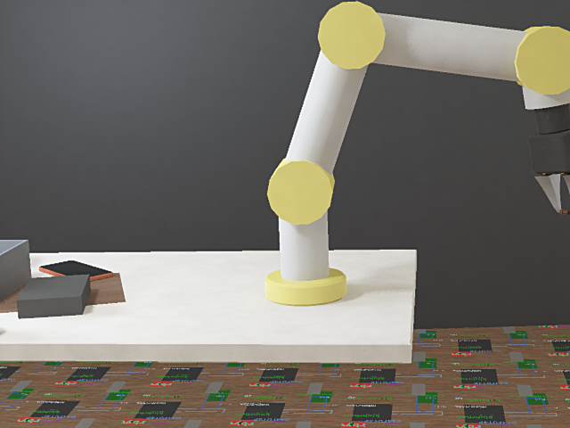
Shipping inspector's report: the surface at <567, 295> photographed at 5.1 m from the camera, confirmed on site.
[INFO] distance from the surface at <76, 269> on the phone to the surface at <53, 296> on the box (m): 0.34
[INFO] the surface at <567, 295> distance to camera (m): 5.1
